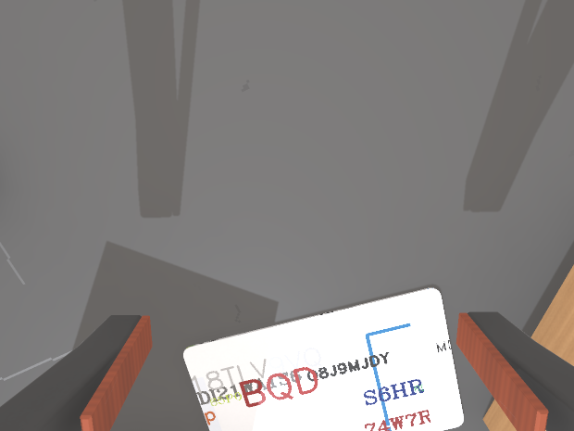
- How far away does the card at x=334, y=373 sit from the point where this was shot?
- 15.6 centimeters
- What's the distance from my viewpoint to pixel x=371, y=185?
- 14 centimeters
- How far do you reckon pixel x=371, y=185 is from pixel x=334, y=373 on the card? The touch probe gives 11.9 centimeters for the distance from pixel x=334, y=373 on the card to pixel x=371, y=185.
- 11.9 centimeters
